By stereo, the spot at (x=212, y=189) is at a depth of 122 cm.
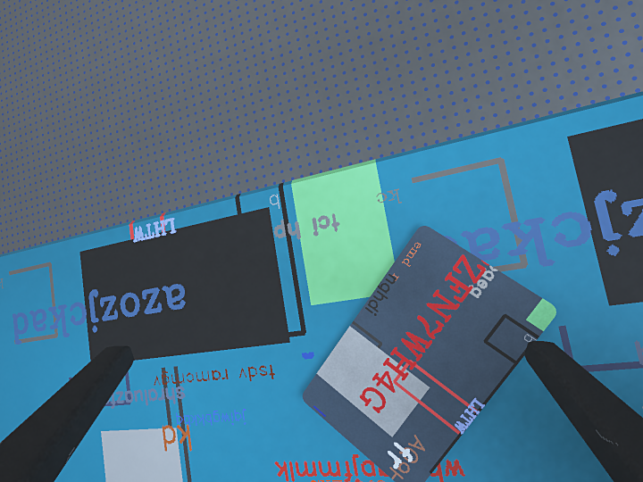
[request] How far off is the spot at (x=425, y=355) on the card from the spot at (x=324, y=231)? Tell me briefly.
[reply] 7 cm
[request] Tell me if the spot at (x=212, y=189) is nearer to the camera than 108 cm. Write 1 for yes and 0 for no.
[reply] 0
